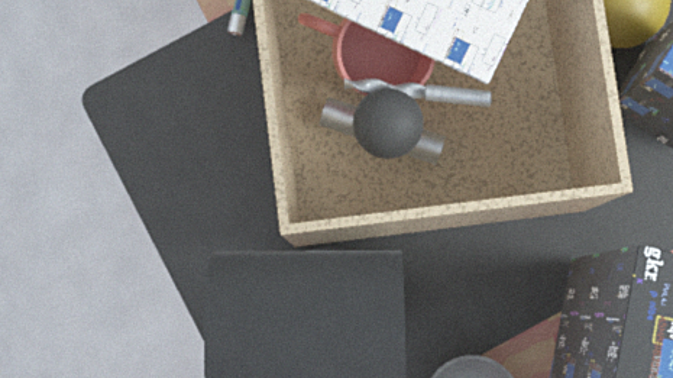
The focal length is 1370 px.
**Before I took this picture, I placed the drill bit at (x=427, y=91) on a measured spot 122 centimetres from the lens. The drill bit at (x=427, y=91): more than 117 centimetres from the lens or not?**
Yes

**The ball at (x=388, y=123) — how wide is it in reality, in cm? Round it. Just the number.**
6

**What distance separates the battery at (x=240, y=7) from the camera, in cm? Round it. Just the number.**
138

